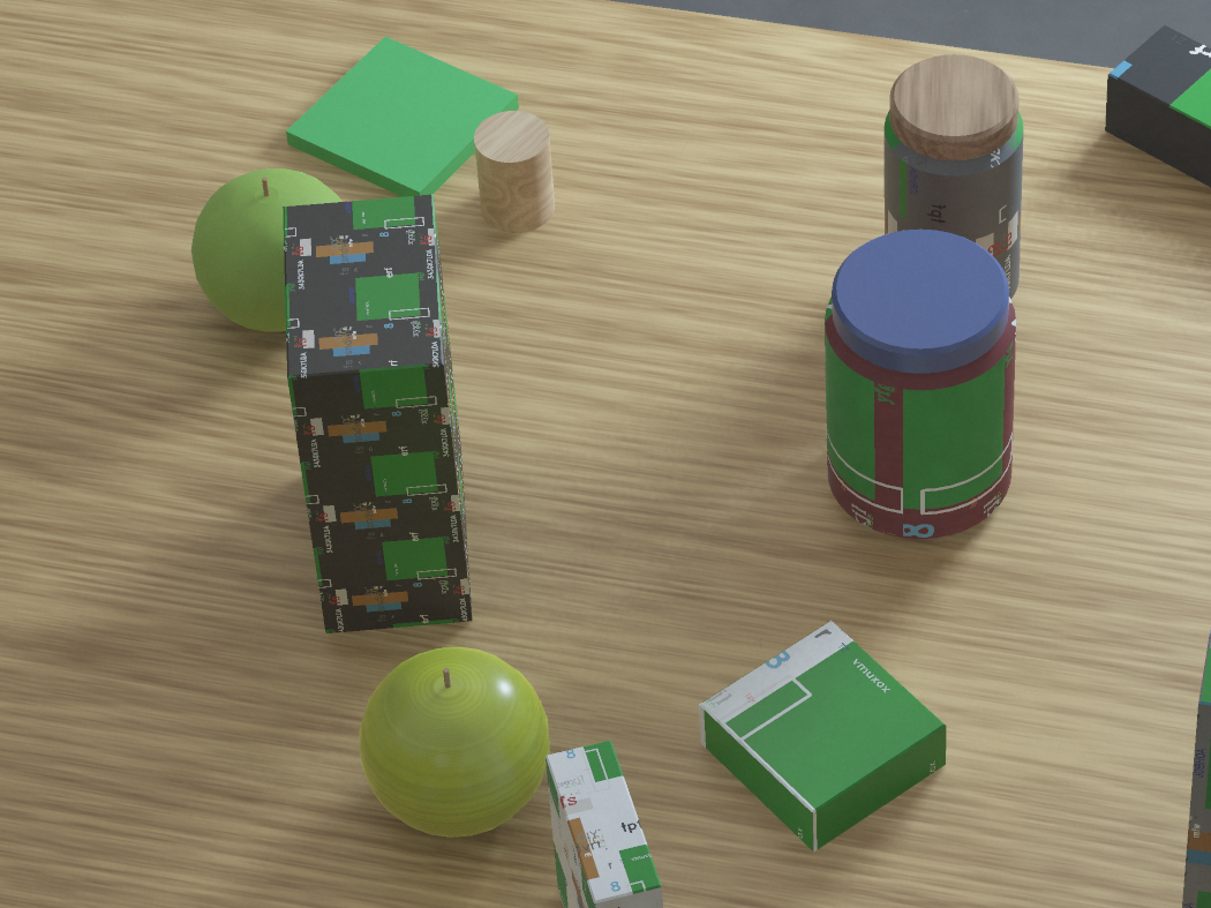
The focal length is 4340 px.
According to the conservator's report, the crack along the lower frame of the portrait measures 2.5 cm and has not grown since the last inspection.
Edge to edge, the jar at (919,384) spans 8 cm.
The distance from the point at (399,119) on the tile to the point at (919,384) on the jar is 38 cm.
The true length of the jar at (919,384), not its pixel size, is 14 cm.
